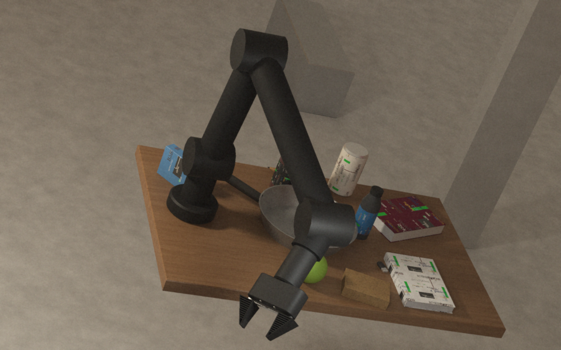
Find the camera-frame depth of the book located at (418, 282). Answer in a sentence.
It's 308 centimeters away.
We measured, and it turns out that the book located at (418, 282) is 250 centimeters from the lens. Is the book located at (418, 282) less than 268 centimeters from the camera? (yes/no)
yes
